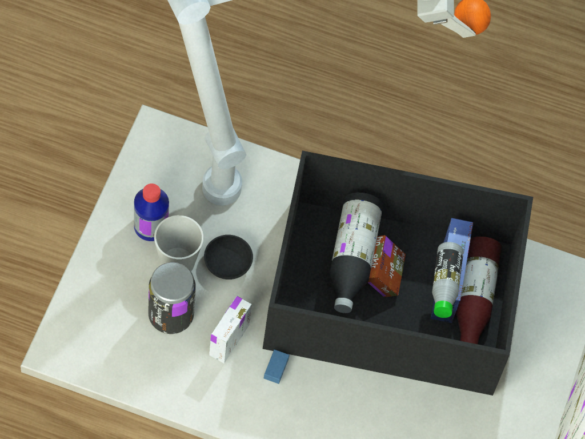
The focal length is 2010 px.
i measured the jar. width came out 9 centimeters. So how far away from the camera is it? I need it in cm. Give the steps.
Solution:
Physical size: about 9.0 cm (your figure)
Opposite edges: (148, 298), (195, 298)
Size in pixels = 195 - 148 = 47 px
Depth = focal length * physical size / size in pixels = 2010 * 9.0 / 47 = 384.9 cm
